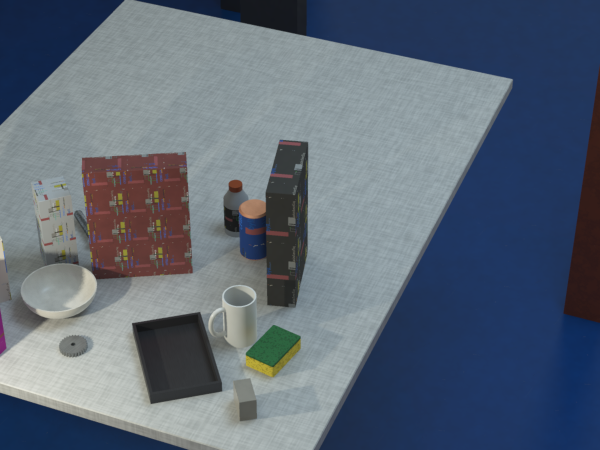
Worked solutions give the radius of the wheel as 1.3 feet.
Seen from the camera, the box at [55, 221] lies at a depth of 10.2 feet.
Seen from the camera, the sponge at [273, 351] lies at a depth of 9.7 feet.
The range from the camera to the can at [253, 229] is 10.4 feet.
